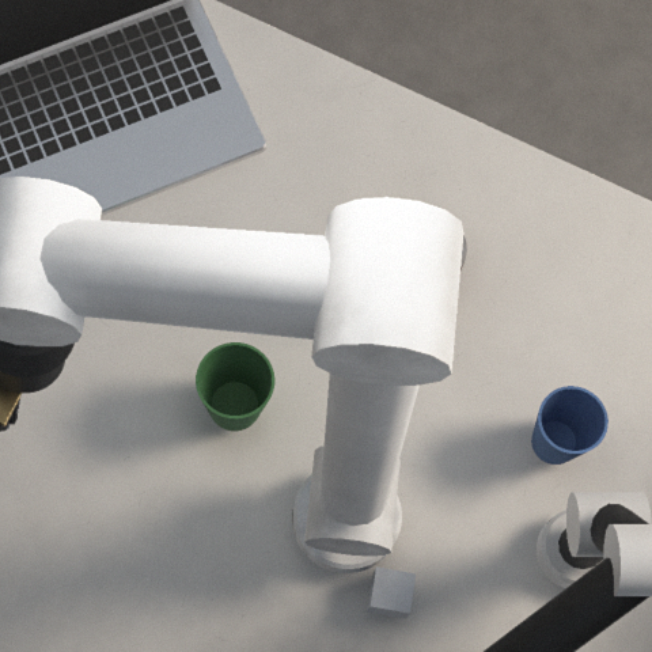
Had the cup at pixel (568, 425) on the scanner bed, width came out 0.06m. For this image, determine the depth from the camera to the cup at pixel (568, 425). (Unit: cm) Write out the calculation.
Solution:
Physical size = 6.0 cm (given)
Edge pixels: (532, 440), (603, 404)
Size in pixels = sqrt((603 - 532)^2 + (440 - 404)^2) = 80 px
Focal length: about 1630 px
Depth = focal length * physical size / size in pixels = 1630 * 6.0 / 80 = 122.2 cm
